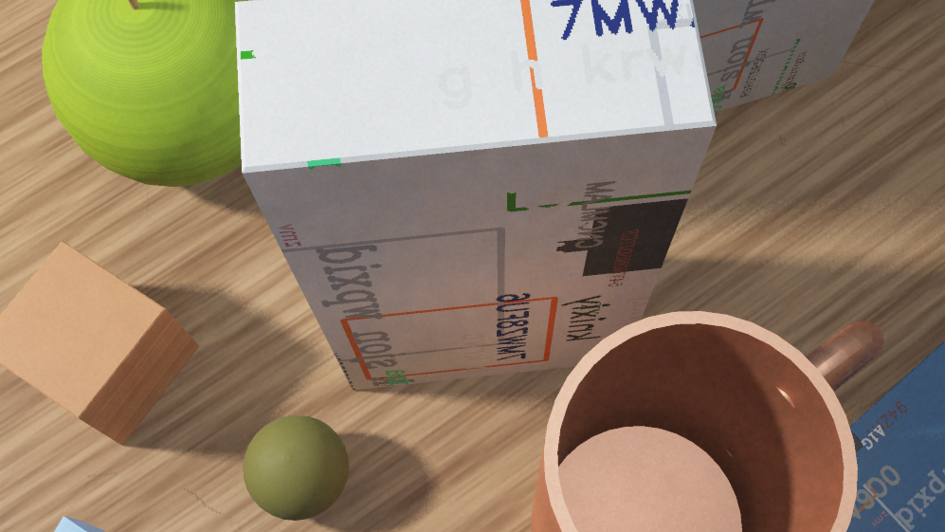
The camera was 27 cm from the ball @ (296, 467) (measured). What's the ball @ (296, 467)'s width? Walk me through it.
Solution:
Depth ≈ 27.0 cm (as stated)
Edges: (258, 504), (333, 429)
Apparent size = √((333 - 258)² + (504 - 429)²) = 106 px
Focal length ≈ 1120 px
True size = depth × apparent size / focal length = 27.0 × 106 / 1120 = 2.6 cm
